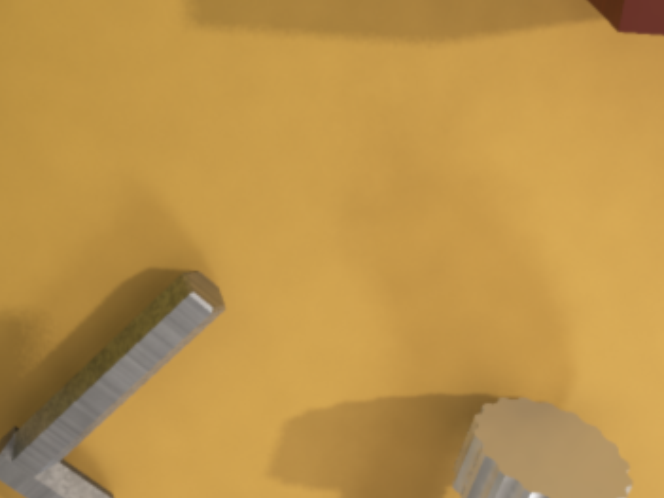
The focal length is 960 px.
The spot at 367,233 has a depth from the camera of 6.3 inches.
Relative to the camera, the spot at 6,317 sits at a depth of 6.7 inches.
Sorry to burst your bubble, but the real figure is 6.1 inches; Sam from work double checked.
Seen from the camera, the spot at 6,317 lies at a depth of 6.1 inches.
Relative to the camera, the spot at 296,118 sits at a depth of 5.5 inches.
